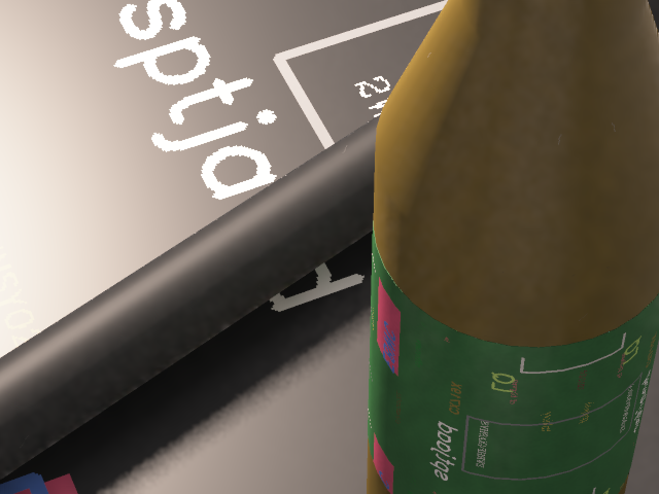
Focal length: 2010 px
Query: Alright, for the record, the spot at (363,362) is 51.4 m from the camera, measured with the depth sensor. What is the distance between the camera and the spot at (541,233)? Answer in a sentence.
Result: The camera is 35.4 centimetres from the spot at (541,233).
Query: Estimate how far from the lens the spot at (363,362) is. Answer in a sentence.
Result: That 51.4 m doesn't fit this picture. I'd estimate 51.4 centimetres.
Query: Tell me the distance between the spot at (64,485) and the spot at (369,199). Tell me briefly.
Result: About 10.8 centimetres apart.
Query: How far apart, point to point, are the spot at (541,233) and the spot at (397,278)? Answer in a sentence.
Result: That's roughly 3.9 centimetres.
